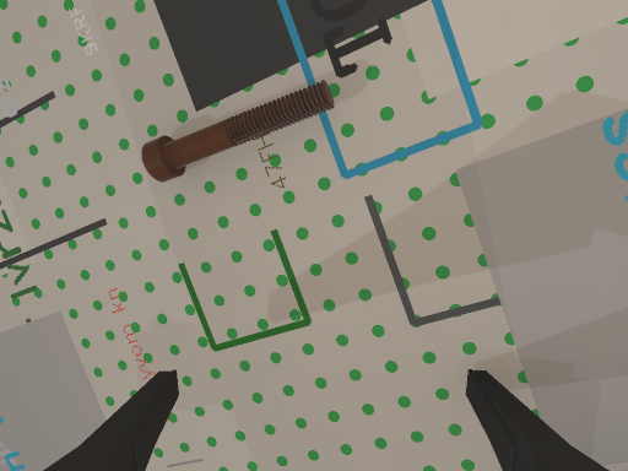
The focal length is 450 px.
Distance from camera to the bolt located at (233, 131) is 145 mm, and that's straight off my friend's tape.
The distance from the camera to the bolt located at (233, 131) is 145 mm.
